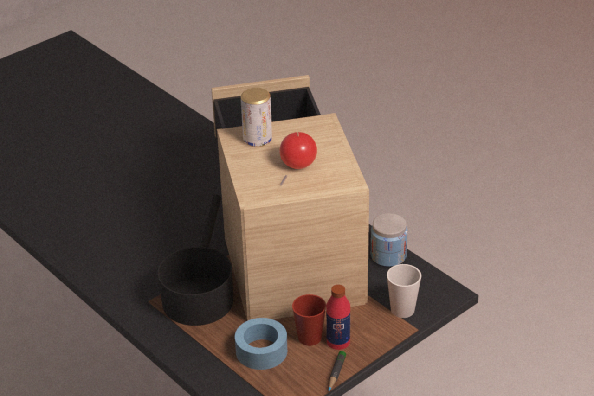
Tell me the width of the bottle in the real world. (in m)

0.05m

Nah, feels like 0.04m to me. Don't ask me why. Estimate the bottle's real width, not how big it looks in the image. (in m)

0.05m

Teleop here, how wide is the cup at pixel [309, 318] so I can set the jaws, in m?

0.06m

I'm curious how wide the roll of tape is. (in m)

0.11m

